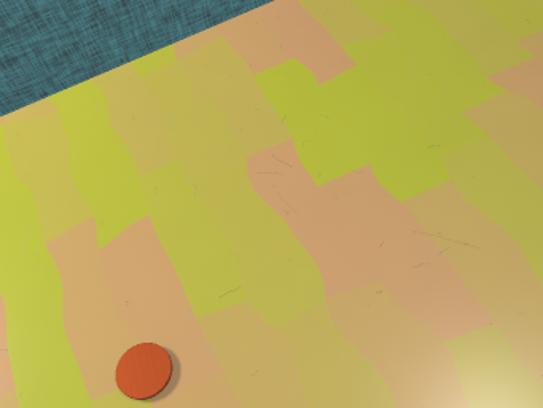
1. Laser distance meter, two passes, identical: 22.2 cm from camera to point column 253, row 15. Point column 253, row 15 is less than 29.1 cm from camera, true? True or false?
True
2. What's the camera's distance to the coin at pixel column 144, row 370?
13.7 cm.
